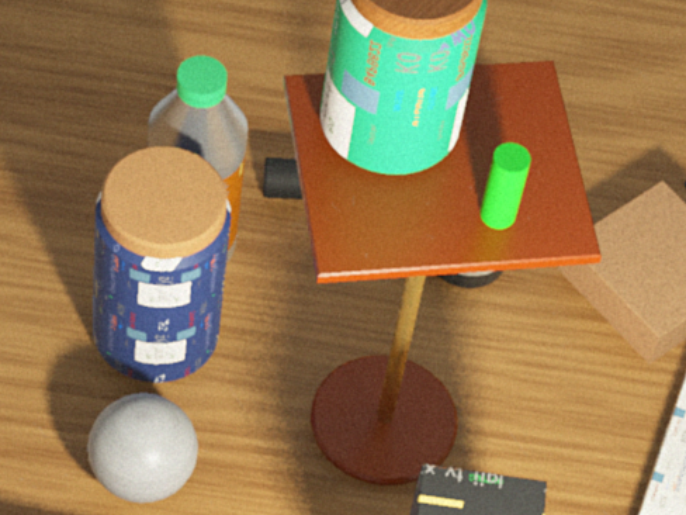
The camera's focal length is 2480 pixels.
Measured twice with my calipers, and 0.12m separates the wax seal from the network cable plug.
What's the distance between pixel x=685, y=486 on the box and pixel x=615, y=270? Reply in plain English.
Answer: Pixel x=685, y=486 on the box and pixel x=615, y=270 are 0.16m apart.
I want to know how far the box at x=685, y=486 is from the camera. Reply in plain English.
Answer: The distance between the lens and the box at x=685, y=486 is 1.53m.
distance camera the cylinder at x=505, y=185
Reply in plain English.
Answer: The camera is separated from the cylinder at x=505, y=185 by 1.3m.
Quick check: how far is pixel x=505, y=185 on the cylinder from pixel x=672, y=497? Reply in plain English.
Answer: As the crow flies, pixel x=505, y=185 on the cylinder to pixel x=672, y=497 is 0.32m.
